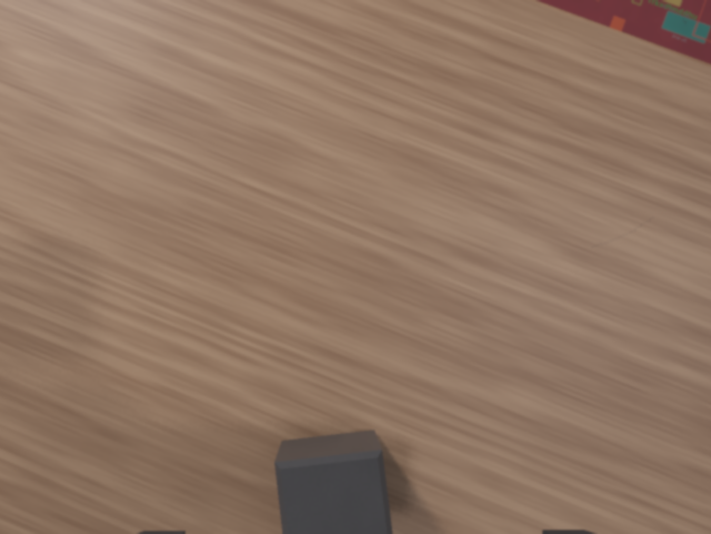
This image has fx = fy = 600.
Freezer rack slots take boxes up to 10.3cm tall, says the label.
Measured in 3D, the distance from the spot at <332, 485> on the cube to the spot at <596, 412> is 8.2cm.
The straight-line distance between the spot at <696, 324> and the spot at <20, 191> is 20.4cm.
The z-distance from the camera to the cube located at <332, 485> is 14.7cm.
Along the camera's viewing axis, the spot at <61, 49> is 17.8cm out.
